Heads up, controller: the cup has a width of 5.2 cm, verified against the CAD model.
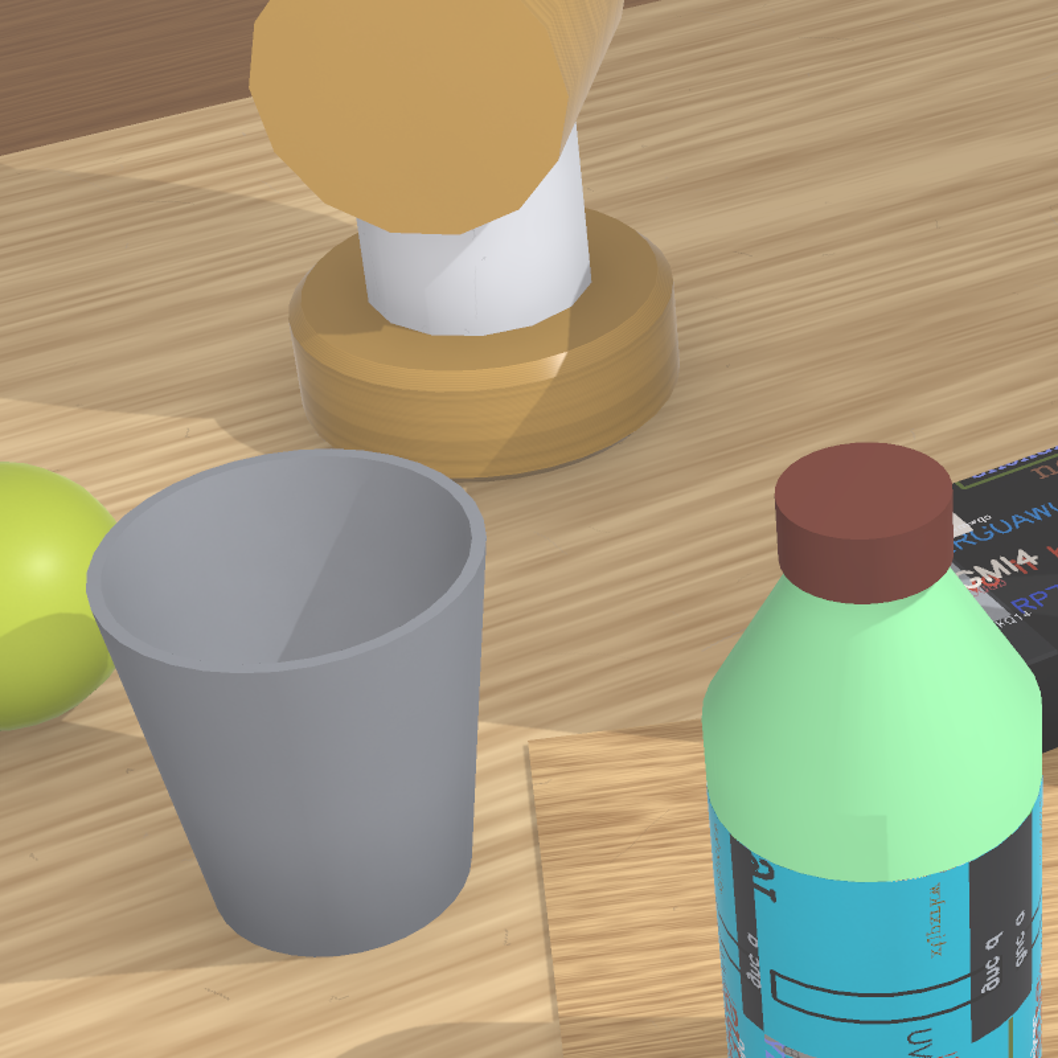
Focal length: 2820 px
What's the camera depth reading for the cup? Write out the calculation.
Real size: about 5.2 cm, as given
Opposite edges: (158, 765), (482, 628)
Apparent size = sqrt((482 - 158)^2 + (765 - 628)^2) = 352 px
Depth = focal length * real size / apparent size = 2820 * 5.2 / 352 = 41.7 cm
